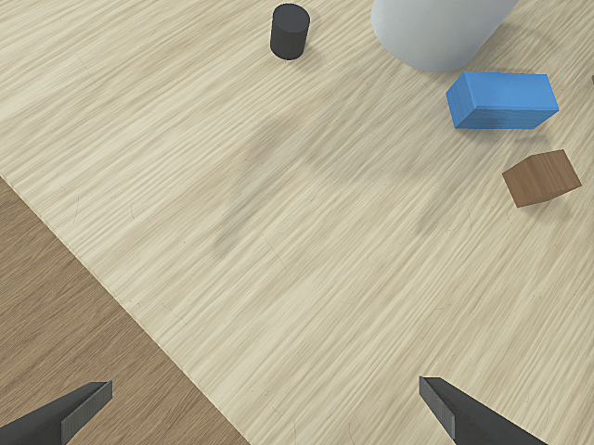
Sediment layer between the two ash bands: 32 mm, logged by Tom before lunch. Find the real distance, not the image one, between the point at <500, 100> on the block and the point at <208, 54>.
Close to 198 mm.
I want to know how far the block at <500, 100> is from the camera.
That's 232 mm.
